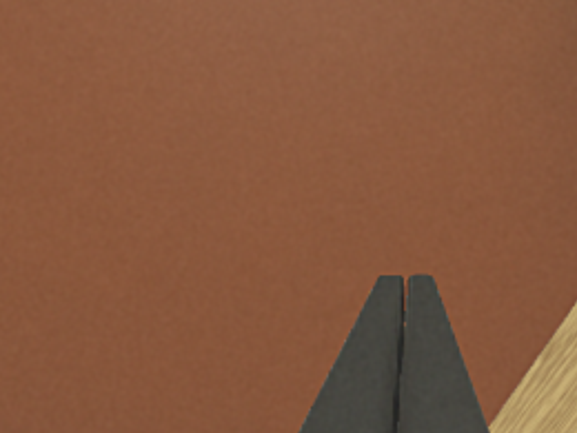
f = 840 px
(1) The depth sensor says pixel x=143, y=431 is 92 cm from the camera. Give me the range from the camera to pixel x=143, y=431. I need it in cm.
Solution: 92 cm.
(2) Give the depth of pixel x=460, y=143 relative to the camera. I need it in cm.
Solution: 64.4 cm.
